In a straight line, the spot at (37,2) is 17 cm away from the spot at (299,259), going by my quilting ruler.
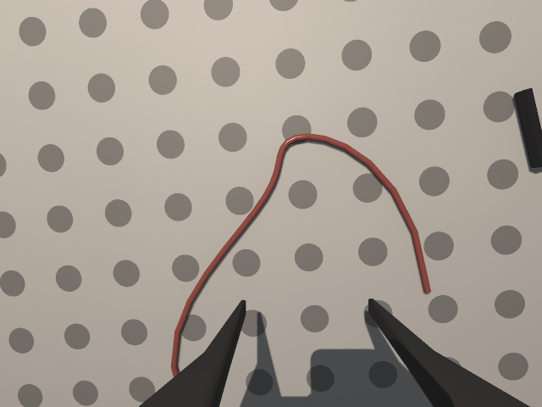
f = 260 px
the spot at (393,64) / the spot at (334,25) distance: 3.1 cm
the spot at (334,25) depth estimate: 11.5 cm
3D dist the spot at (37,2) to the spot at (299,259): 17 cm
